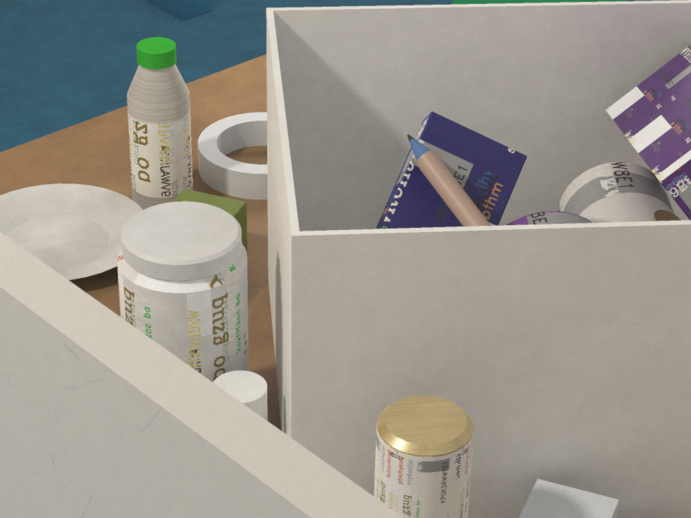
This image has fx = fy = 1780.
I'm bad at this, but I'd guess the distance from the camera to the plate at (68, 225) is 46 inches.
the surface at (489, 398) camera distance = 40.7 inches.
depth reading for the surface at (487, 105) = 49.9 inches.
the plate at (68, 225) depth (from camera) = 54.5 inches.
